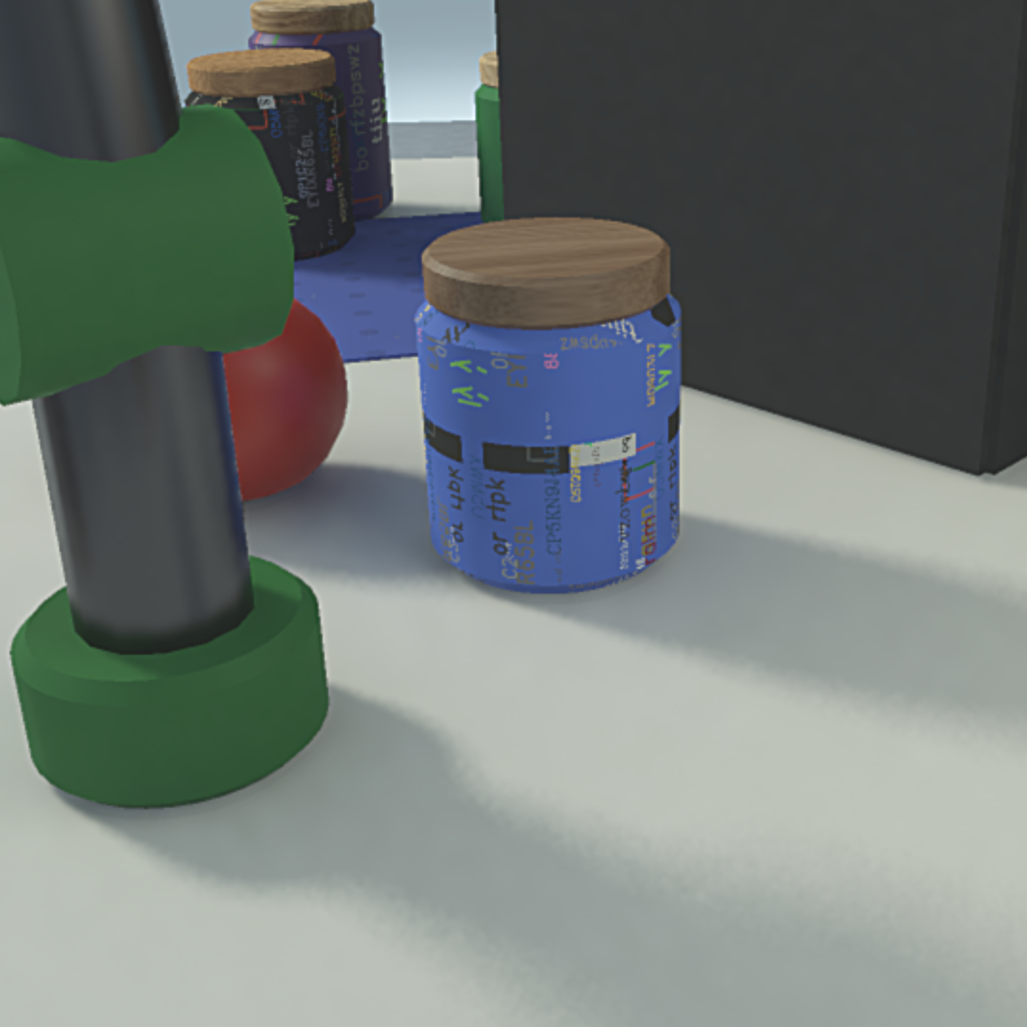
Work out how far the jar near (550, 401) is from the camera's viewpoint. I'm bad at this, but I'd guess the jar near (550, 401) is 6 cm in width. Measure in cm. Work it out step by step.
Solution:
Actual size ~ 7.5 cm
Endpoints: (422, 405), (678, 405)
Size in the image = 678 - 422 = 256 px
Focal length ~ 1450 px
Depth = focal length * actual size / size in the image = 1450 * 7.5 / 256 = 42.5 cm
